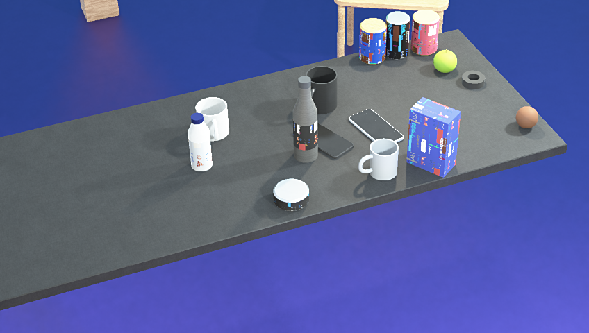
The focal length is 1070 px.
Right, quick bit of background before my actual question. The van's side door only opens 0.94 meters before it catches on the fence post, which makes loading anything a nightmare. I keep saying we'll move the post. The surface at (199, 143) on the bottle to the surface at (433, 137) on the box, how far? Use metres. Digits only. 0.56
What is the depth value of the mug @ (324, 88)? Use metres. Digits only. 2.76
